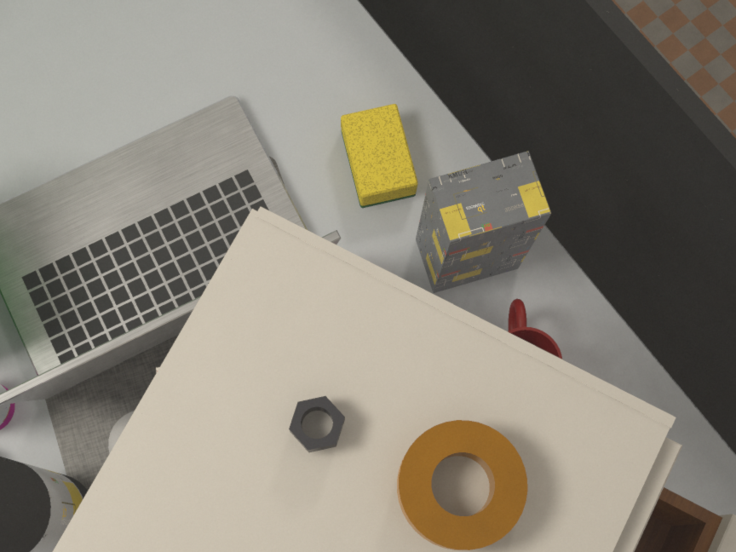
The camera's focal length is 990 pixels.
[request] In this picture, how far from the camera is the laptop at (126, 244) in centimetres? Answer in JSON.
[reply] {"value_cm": 104.5}
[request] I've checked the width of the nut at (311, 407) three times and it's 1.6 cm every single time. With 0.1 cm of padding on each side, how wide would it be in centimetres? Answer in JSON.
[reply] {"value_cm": 1.8}
